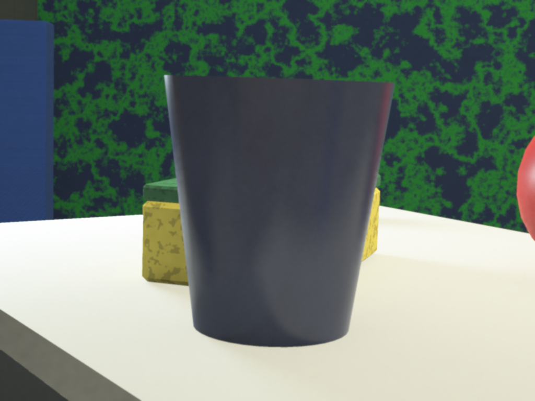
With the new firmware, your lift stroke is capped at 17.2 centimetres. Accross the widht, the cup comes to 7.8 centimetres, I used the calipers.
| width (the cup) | 7.8 centimetres |
